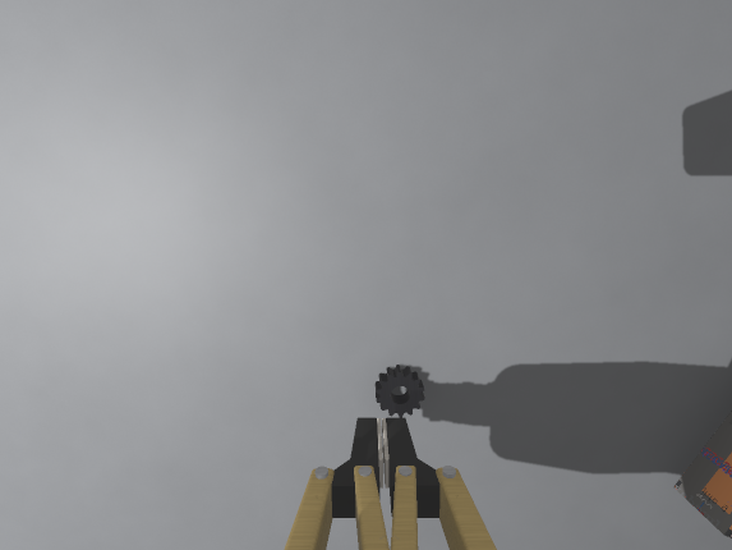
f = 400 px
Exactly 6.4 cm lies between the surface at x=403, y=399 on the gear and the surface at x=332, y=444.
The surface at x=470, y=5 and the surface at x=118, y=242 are 26.3 cm apart.
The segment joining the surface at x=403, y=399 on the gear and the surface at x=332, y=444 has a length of 6.4 cm.
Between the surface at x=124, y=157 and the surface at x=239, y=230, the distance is 8.3 cm.
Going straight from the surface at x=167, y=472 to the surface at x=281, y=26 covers 31.5 cm.
